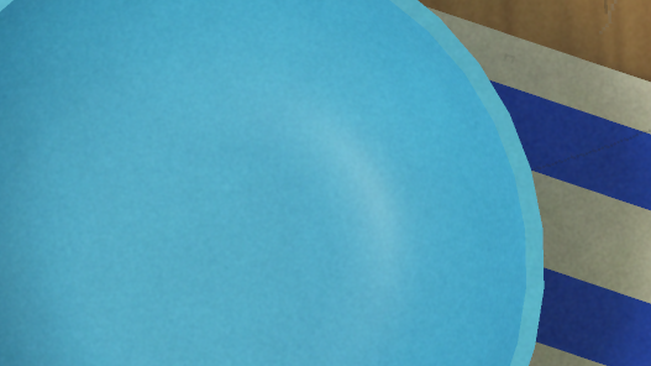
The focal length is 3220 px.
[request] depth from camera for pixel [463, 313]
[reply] The scene depth at pixel [463, 313] is 566 millimetres.
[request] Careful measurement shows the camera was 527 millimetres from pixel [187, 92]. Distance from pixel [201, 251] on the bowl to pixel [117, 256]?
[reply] The direct distance between pixel [201, 251] on the bowl and pixel [117, 256] works out to 14 millimetres.
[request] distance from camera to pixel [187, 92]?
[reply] The camera sees pixel [187, 92] at a depth of 527 millimetres.
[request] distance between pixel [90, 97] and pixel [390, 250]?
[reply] Between pixel [90, 97] and pixel [390, 250], the distance is 55 millimetres.
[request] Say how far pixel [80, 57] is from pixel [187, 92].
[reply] The straight-line distance between pixel [80, 57] and pixel [187, 92] is 19 millimetres.
